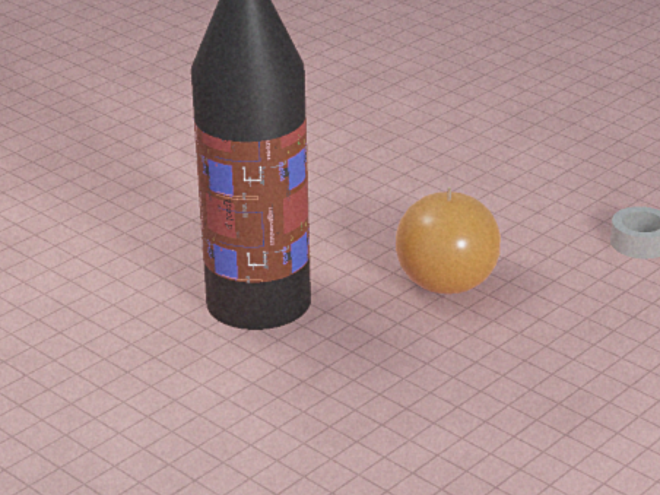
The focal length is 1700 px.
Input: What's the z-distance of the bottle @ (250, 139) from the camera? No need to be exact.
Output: Depth: 114 centimetres.
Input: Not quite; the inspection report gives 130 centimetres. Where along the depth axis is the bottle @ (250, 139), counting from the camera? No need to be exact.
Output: The camera is 130 centimetres from the bottle @ (250, 139).
